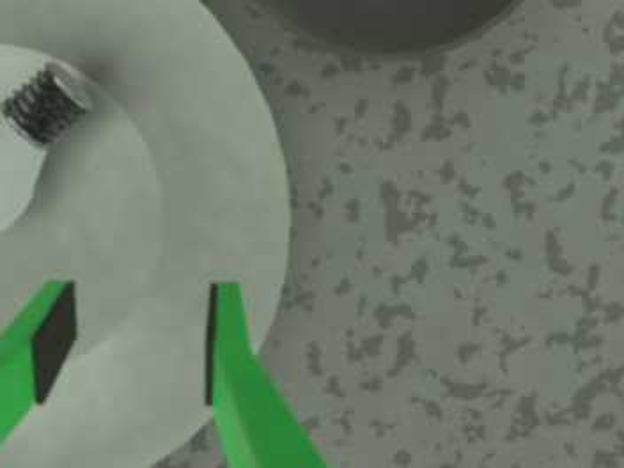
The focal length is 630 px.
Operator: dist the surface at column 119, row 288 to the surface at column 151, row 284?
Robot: 15 mm.
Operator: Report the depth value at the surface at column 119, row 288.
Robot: 291 mm.
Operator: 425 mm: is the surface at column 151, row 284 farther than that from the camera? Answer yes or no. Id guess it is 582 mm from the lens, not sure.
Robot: No.
